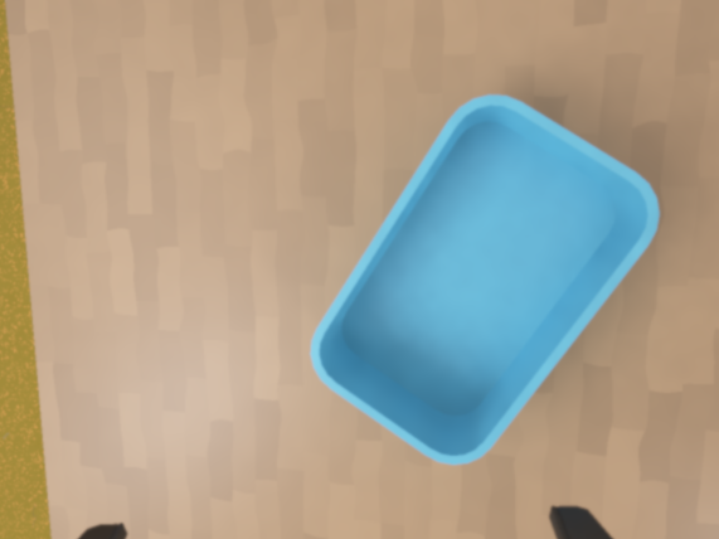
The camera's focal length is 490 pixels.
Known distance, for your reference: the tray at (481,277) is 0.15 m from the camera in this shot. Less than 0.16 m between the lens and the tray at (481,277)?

Yes

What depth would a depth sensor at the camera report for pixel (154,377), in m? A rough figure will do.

0.18 m

